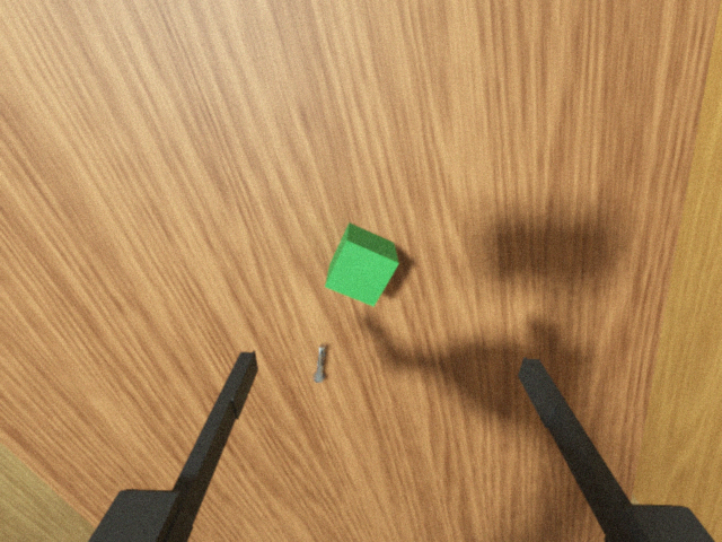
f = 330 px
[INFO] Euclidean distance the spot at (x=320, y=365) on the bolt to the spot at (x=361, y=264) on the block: 10.4 cm
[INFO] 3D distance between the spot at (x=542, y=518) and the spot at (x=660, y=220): 32.9 cm
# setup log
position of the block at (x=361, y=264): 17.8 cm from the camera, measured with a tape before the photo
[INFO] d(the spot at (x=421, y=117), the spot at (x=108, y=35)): 15.7 cm
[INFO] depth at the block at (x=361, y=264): 17.8 cm
